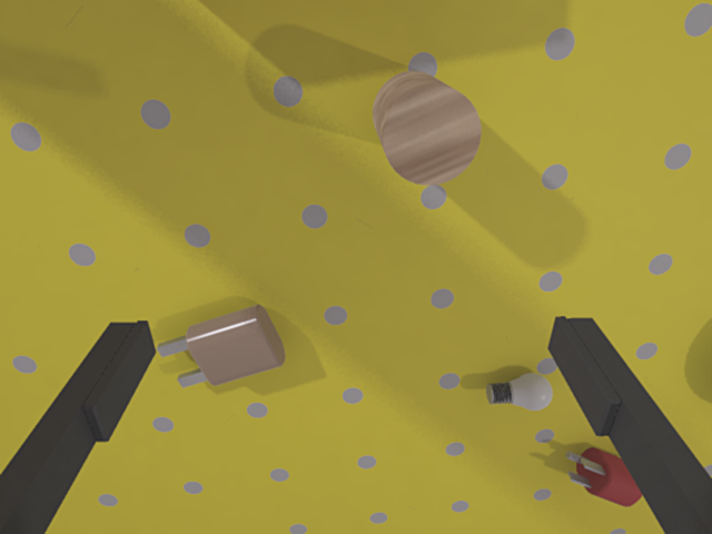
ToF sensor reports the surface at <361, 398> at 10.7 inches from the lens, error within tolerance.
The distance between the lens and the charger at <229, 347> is 9 inches.
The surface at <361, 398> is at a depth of 10.7 inches.
